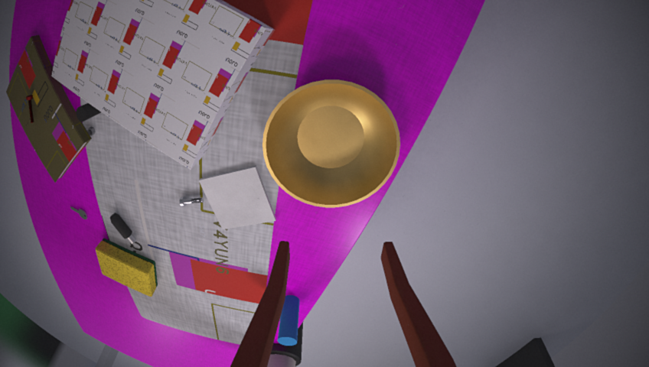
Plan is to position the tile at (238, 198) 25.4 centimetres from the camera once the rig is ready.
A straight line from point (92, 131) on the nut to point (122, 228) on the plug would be 14.1 centimetres long.
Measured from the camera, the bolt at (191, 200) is 29.2 centimetres away.
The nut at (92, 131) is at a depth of 24.8 centimetres.
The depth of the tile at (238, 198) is 29.5 centimetres.
